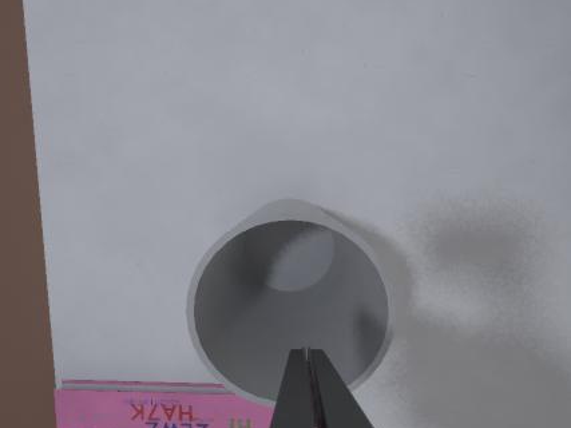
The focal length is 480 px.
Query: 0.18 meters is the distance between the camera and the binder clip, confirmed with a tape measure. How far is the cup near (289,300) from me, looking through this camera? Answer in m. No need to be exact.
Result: roughly 0.27 meters
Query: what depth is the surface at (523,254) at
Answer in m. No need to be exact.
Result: roughly 0.27 meters
